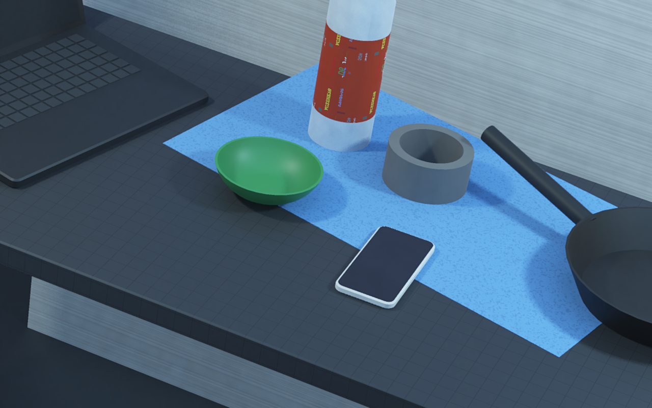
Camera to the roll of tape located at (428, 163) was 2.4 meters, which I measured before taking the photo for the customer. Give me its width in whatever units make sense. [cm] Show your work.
Depth ≈ 240.0 cm (your figure)
Opposite edges: (385, 155), (470, 172)
Span in pixels = √((470 − 385)² + (172 − 155)²) = 87 px
Focal length ≈ 2080 px
Physical span = depth × span in pixels ÷ focal length = 240.0 × 87 ÷ 2080 = 10.0 cm
